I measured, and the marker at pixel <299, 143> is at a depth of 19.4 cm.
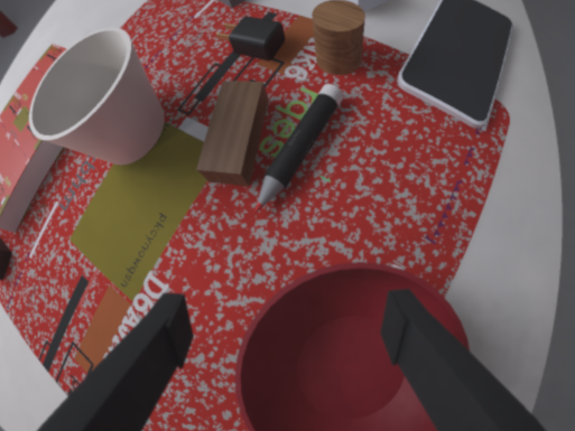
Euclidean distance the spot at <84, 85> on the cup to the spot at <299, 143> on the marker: 18.1 cm
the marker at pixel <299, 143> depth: 19.4 cm
